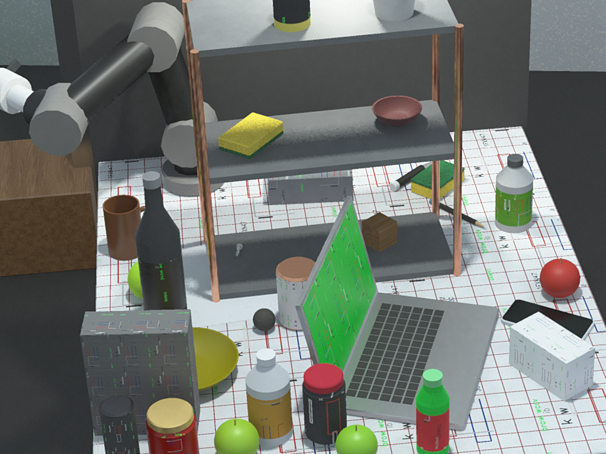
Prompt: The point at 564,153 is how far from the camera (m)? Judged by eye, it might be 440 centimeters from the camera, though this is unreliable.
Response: 4.94 meters

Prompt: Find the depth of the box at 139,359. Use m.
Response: 2.58 meters

